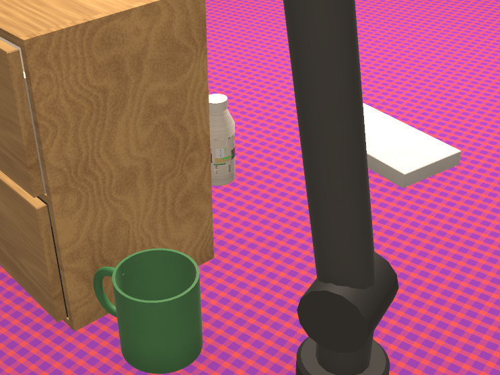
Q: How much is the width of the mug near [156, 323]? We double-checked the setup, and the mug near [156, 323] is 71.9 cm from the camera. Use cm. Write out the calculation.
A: Depth = 71.9 cm (given)
Opposite edges: (118, 328), (199, 292)
Apparent size = √((199 - 118)² + (328 - 292)²) = 89 px
Focal length ≈ 750 px
Physical size = depth × apparent size / focal length = 71.9 × 89 / 750 = 8.5 cm
